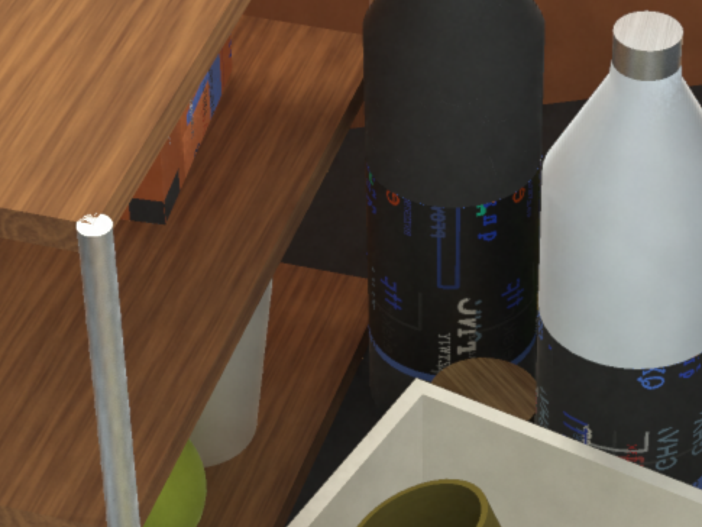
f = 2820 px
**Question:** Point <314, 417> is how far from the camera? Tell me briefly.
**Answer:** The depth is 146.5 cm.

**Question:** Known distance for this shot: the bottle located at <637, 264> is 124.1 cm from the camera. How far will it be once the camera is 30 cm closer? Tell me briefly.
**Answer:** Going by the figure you gave, it's 94.1 cm.

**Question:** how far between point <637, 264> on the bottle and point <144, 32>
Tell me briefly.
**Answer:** 24.4 cm

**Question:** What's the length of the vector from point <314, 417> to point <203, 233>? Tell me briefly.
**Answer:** It comes to 17.7 cm.

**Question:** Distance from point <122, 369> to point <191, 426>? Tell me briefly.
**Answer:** 13.3 cm

